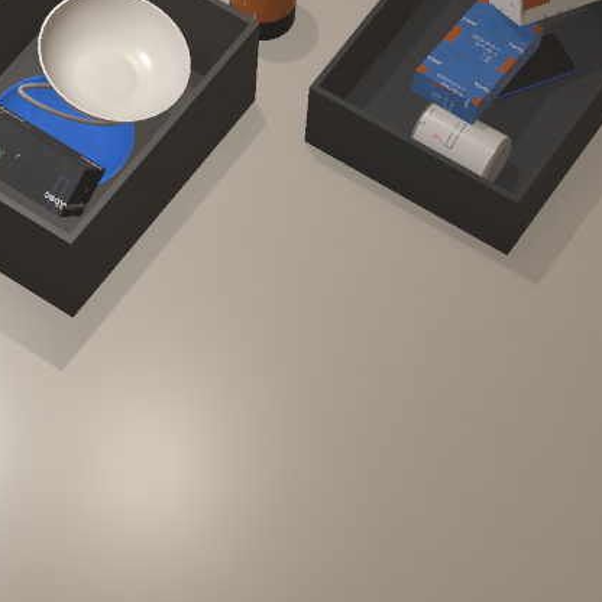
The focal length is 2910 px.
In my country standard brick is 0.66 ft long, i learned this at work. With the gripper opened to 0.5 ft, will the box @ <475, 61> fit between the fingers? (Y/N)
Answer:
Y
